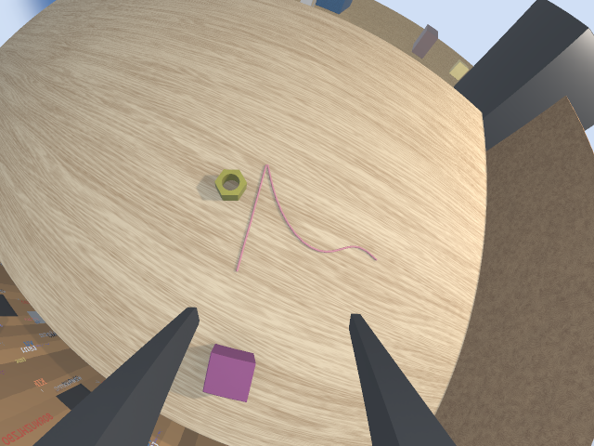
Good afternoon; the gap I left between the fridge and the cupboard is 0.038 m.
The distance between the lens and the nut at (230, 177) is 0.331 m.
